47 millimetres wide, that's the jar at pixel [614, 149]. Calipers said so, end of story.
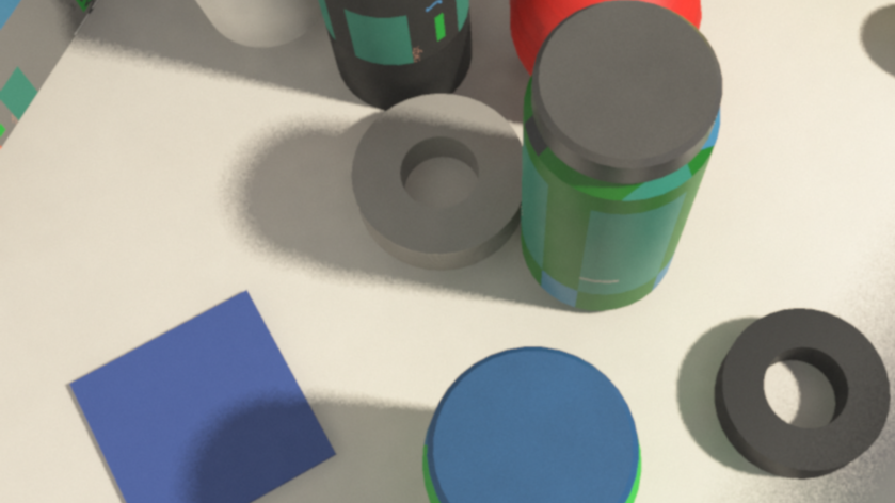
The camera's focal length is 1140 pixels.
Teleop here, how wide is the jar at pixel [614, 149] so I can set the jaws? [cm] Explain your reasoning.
Physical span = 4.7 cm (given)
So the width is 4.7 cm.
